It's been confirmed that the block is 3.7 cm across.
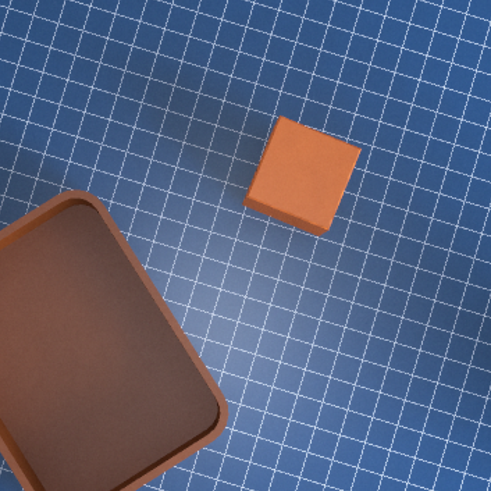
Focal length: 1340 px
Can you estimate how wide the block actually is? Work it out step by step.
Actual size = 3.7 cm (as stated)
No estimate is needed, so the answer is 3.7 cm.
